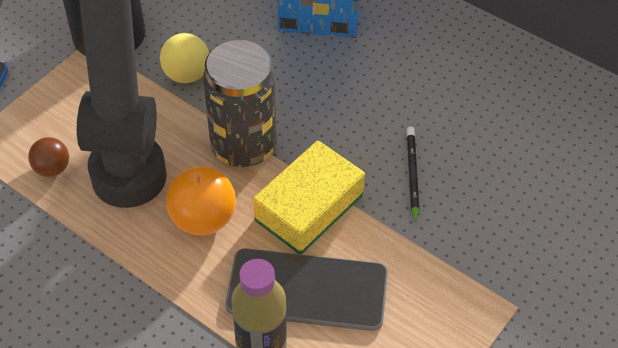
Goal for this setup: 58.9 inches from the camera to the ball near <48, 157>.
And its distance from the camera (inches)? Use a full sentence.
The ball near <48, 157> sits 43.1 inches from the camera.

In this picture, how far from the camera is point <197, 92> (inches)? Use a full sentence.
The z-distance from the camera to point <197, 92> is 47.4 inches.

